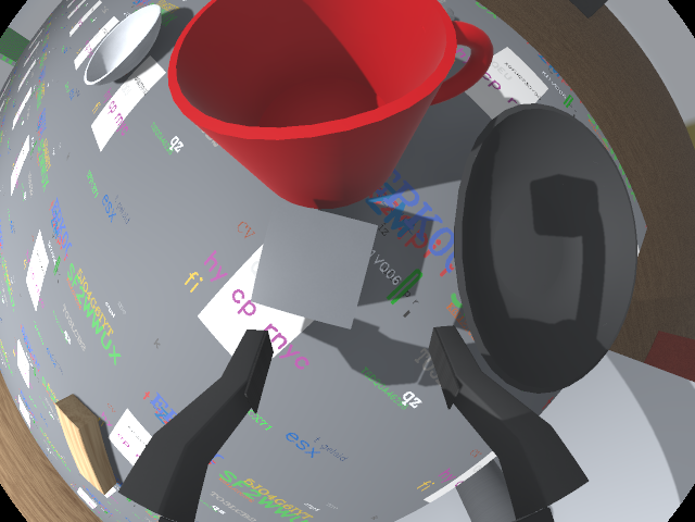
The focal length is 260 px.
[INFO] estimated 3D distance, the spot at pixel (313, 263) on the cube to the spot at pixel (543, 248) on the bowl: 138 mm.
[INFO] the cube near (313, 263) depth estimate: 91 mm.
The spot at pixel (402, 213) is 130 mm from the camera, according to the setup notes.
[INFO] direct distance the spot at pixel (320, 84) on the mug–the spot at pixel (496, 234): 132 mm.
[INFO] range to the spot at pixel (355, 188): 100 mm.
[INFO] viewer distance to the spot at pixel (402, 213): 130 mm.
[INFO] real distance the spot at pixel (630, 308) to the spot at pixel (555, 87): 1608 mm.
